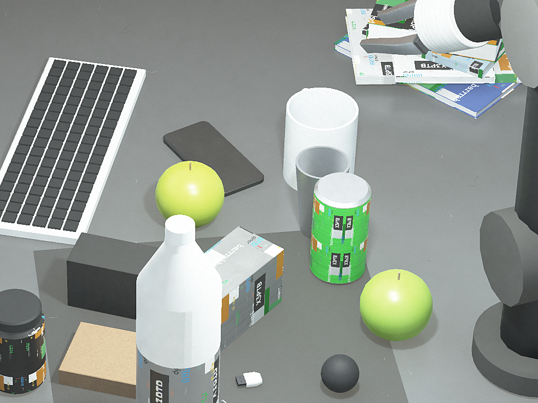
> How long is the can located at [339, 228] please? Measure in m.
about 0.13 m
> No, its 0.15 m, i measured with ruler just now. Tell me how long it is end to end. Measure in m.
0.15 m
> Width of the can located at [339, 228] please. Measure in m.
about 0.07 m
